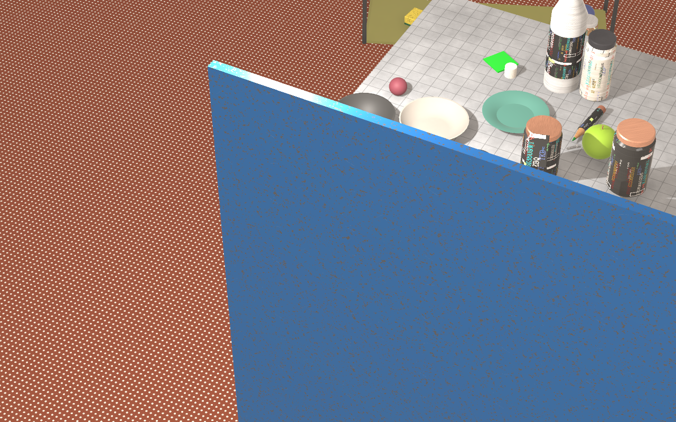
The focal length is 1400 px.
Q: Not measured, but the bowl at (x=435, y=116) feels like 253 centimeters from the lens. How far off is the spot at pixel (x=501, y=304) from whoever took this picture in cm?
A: 243
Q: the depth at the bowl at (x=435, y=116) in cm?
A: 298
